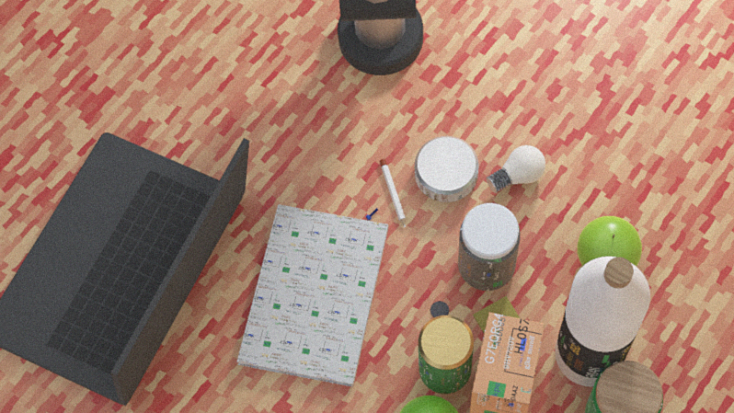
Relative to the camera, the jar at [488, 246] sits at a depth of 1.67m.
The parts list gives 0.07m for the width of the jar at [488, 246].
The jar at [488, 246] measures 0.07m across.
